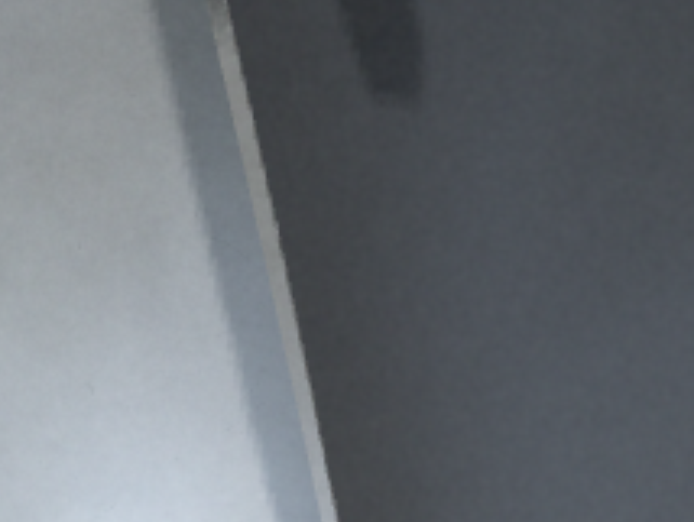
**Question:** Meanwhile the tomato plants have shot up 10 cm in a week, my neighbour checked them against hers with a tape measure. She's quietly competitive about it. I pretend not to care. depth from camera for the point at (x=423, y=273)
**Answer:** around 16 cm

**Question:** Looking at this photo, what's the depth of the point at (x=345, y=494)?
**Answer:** around 17 cm

